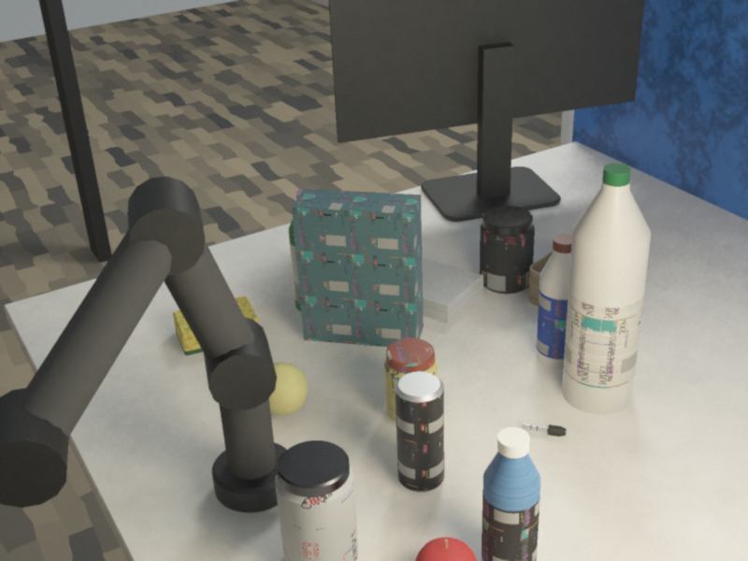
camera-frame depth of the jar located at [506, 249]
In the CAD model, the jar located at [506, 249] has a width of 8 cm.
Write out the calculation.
Real size = 8.0 cm (from the question)
Edges: (480, 249), (533, 249)
Size in pixels = 533 - 480 = 53 px
Focal length ~ 980 px
Depth = focal length * real size / size in pixels = 980 * 8.0 / 53 = 147.9 cm
